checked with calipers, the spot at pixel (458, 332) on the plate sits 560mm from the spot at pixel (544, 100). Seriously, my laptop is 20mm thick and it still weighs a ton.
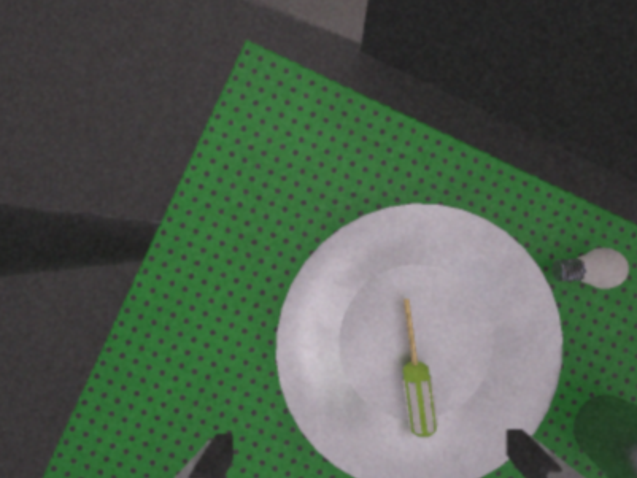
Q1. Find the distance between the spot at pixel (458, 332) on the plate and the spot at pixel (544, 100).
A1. 560mm

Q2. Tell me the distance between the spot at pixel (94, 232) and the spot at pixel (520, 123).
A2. approx. 718mm

